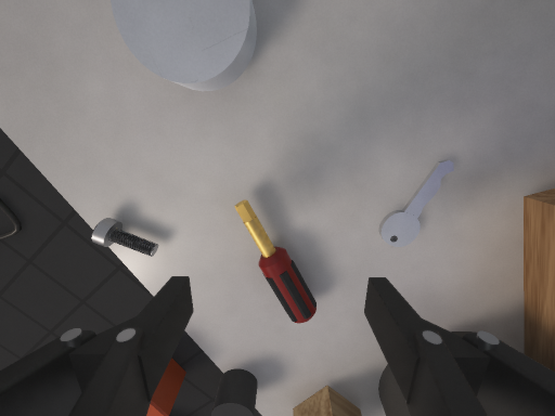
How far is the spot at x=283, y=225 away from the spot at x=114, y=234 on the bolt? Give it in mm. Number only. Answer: 93
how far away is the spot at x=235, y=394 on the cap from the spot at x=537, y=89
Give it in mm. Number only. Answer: 236
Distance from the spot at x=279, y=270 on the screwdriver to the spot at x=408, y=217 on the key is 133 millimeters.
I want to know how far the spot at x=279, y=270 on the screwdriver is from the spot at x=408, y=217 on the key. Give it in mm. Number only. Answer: 133
